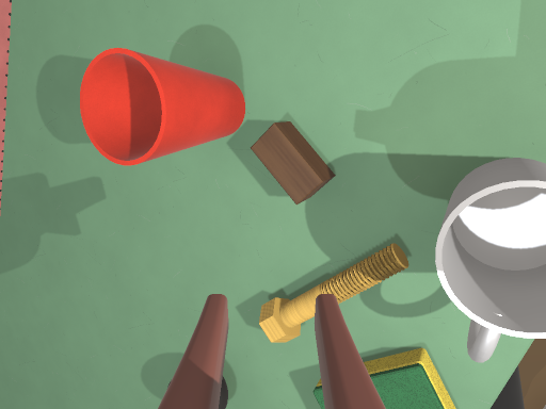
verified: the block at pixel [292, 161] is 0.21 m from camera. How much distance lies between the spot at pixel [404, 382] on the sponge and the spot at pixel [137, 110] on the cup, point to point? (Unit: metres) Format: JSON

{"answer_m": 0.194}

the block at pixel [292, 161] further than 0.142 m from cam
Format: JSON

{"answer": true}

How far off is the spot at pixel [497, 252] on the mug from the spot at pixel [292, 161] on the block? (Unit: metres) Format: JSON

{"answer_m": 0.106}

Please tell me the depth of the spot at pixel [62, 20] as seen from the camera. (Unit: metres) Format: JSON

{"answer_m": 0.287}

